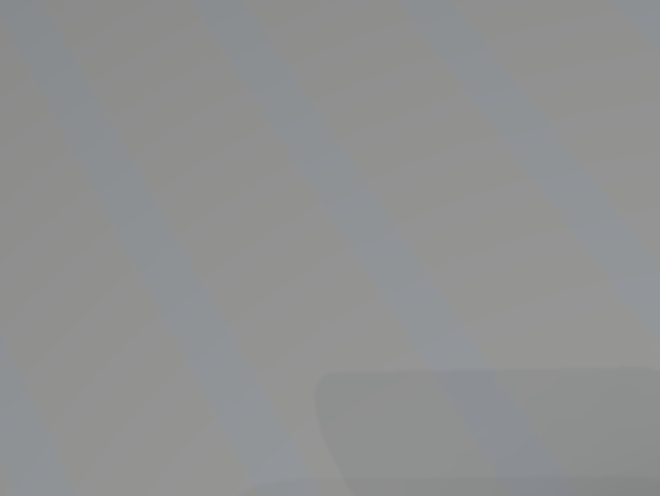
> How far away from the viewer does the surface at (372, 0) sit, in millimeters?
265 millimeters
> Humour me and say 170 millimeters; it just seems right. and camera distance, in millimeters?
265 millimeters
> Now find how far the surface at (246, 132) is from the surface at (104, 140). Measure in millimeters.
34 millimeters
